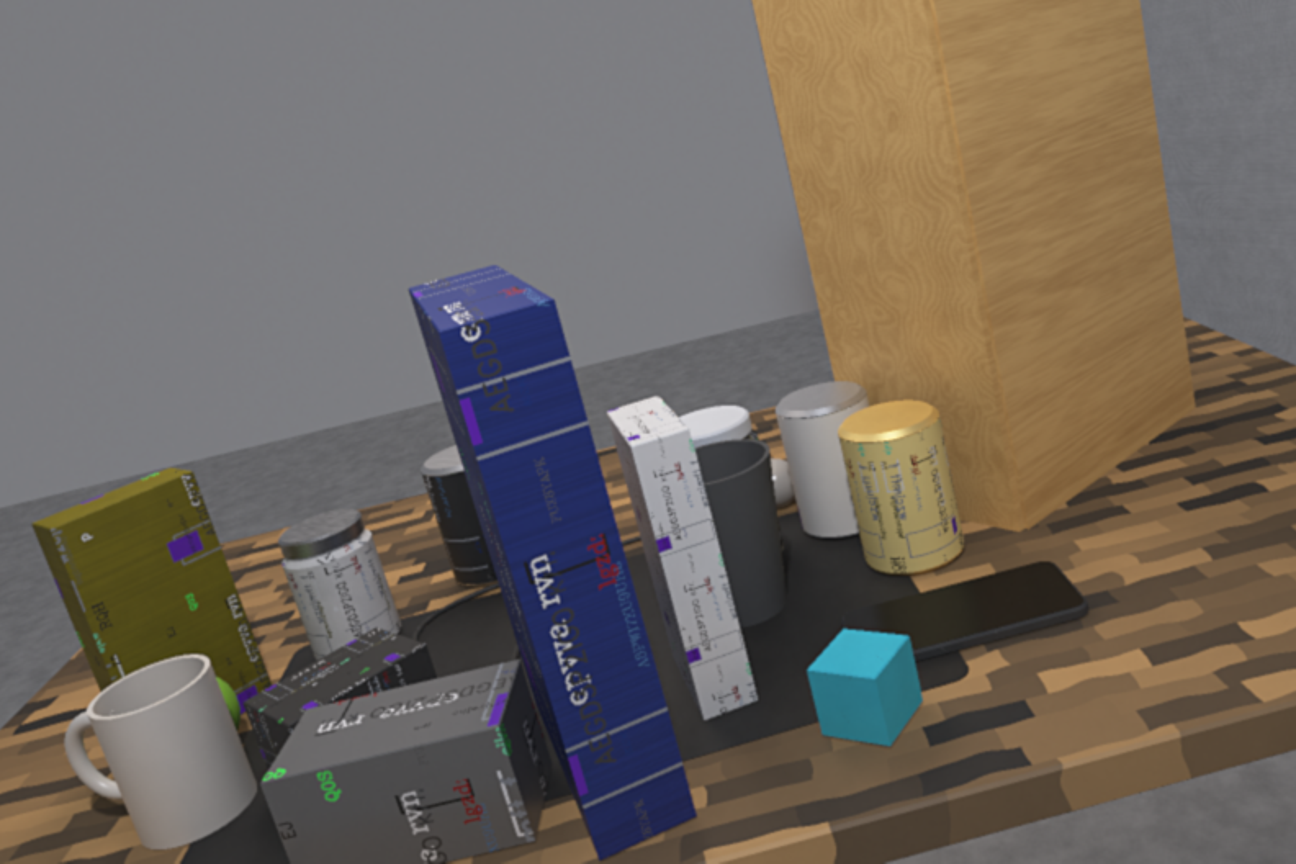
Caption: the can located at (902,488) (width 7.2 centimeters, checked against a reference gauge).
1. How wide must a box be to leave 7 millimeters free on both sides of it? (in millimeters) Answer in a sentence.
It works out to 86 millimeters.
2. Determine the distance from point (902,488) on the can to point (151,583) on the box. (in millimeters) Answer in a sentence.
Taking depth into account, point (902,488) on the can and point (151,583) on the box are 525 millimeters apart.
